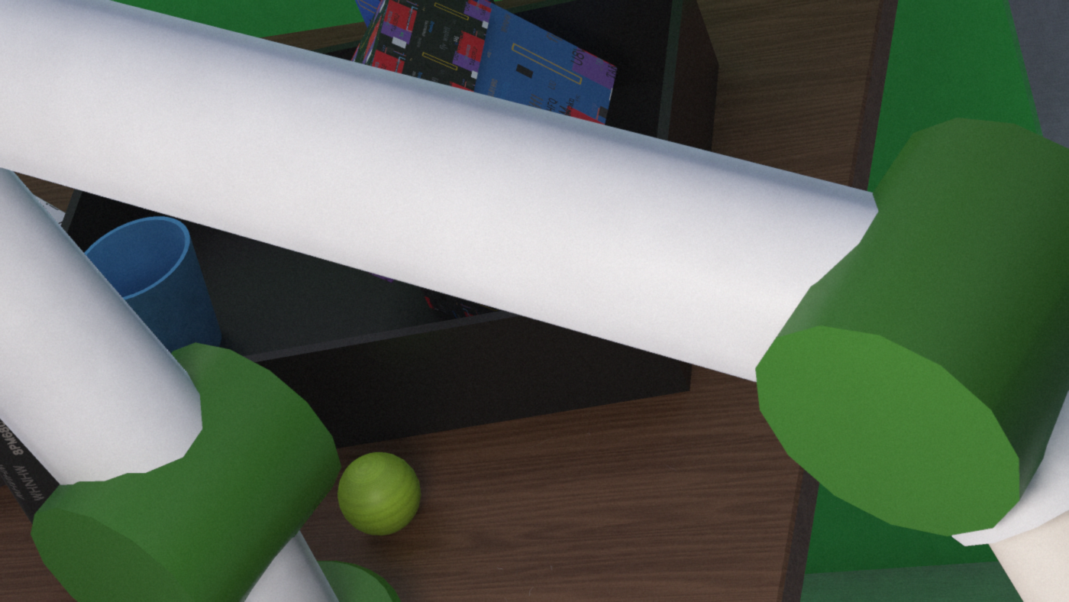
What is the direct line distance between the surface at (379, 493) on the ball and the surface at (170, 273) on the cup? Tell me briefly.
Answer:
Roughly 0.23 m in a straight line.
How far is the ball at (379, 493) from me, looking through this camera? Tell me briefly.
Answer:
I'd say 1.4 m.
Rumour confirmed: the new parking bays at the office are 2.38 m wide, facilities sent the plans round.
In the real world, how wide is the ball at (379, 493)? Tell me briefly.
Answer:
0.04 m wide.
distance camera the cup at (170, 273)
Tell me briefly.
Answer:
1.54 m or so.
